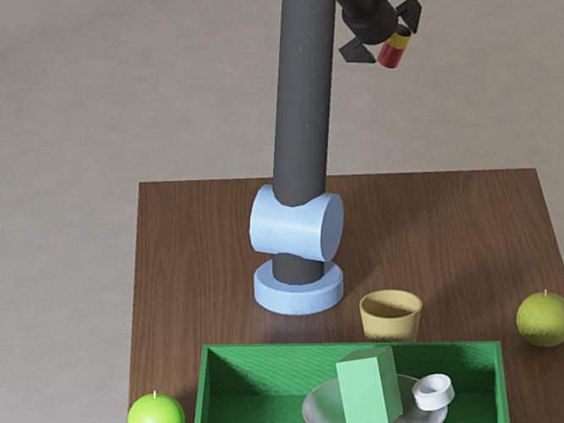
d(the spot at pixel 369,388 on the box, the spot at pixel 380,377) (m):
0.02
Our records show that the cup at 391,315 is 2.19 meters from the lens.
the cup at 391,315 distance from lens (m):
2.19
